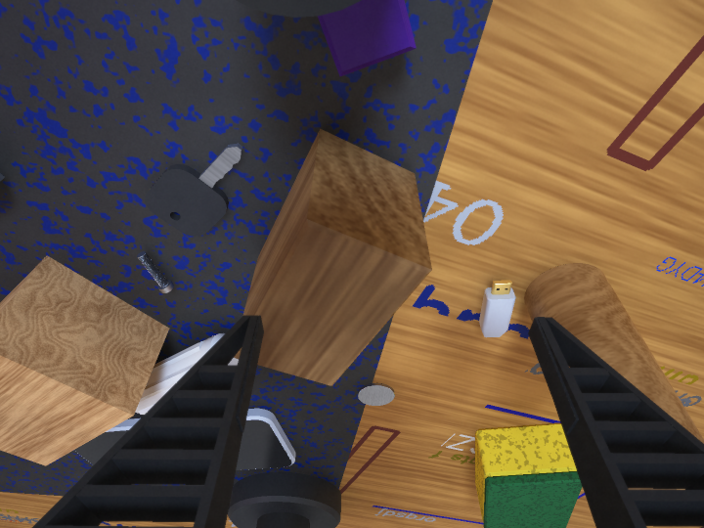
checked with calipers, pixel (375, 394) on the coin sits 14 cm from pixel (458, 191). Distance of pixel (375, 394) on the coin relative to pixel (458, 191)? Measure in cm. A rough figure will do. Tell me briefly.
Based on your figure, 14 cm.
